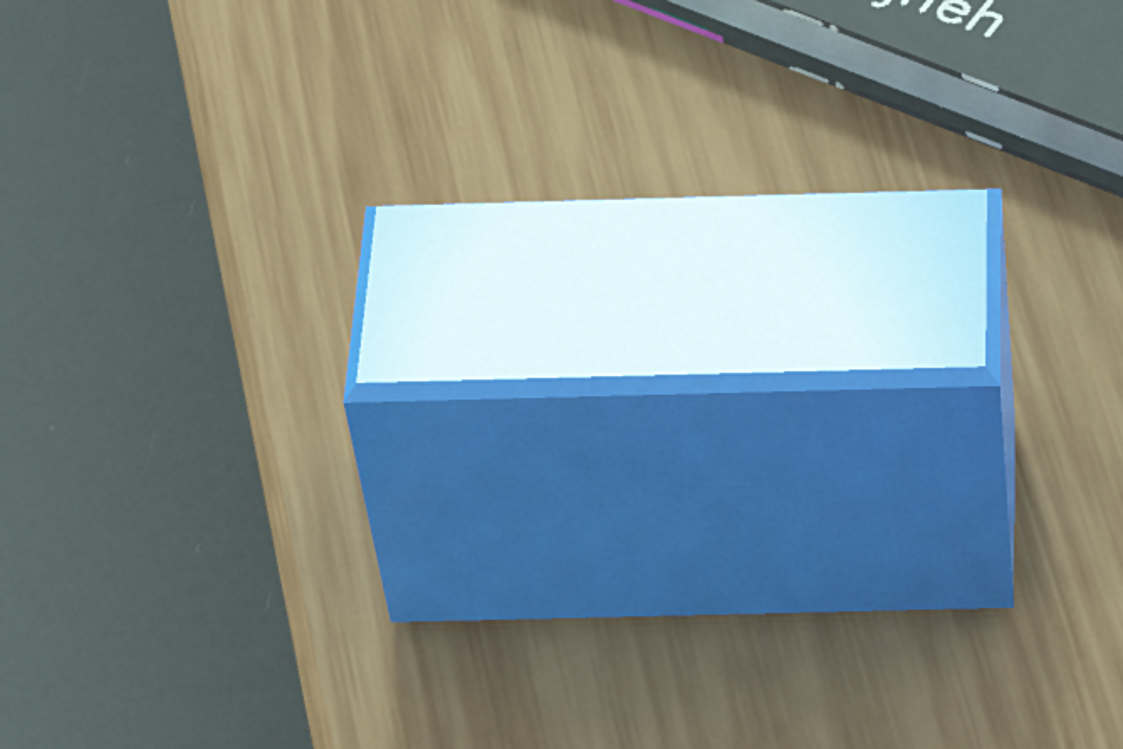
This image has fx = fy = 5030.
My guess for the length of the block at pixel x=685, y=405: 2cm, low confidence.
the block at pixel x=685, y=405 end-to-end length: 6cm
